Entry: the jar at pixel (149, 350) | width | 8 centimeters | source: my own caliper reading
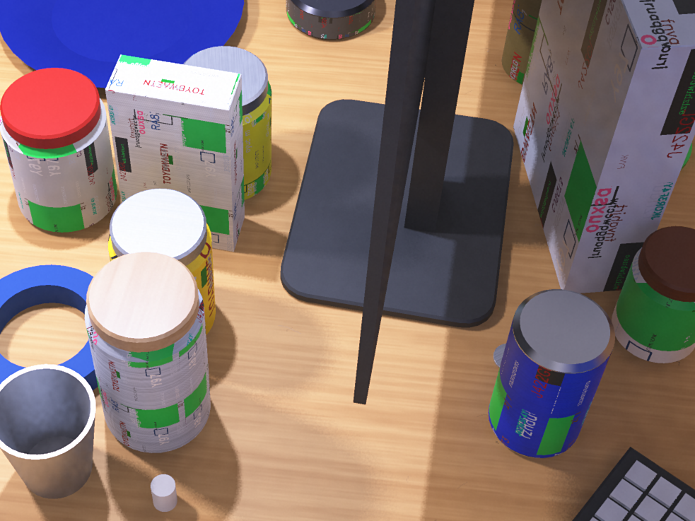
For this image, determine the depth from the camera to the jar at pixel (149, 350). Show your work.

Actual span = 8.0 cm (from the question)
Edges: (92, 356), (207, 347)
Span in pixels = sqrt((207 - 92)^2 + (356 - 347)^2) = 115 px
Focal length ≈ 1240 px
Depth = focal length * actual span / span in pixels = 1240 * 8.0 / 115 = 86.3 cm
